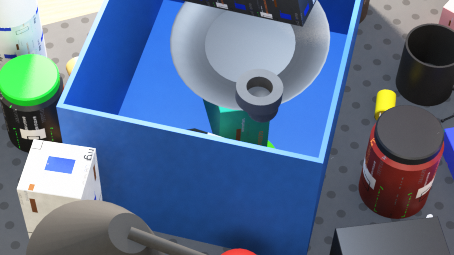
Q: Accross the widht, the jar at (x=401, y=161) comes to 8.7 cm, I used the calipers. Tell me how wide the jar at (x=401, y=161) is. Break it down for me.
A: Real size: about 8.7 cm (your figure)
No estimate is needed, so the answer is 8.7 cm.
